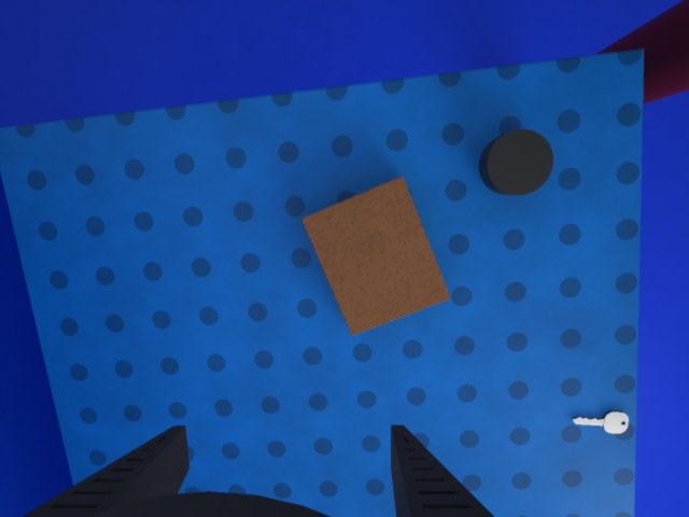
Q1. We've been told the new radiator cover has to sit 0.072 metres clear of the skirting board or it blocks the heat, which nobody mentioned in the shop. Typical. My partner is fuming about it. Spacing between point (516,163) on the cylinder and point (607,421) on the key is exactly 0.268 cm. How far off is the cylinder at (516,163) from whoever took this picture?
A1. 0.328 metres

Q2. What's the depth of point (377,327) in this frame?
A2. 0.386 metres

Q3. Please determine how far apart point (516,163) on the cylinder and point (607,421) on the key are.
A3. 0.268 cm can't be right. It looks like about 0.268 metres.

